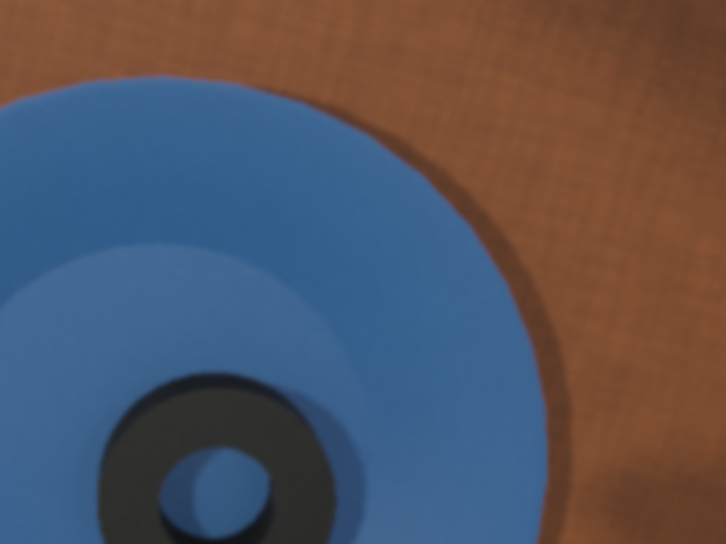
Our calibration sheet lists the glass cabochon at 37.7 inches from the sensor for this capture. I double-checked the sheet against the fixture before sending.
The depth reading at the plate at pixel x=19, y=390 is 16 inches.
